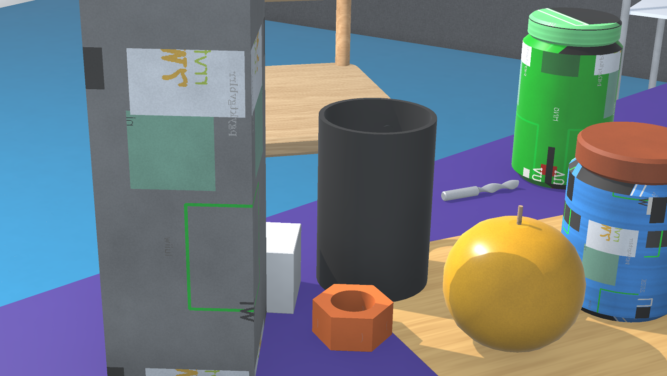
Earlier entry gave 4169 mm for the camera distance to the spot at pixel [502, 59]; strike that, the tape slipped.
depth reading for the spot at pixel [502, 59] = 3790 mm
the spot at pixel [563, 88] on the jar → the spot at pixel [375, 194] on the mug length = 231 mm
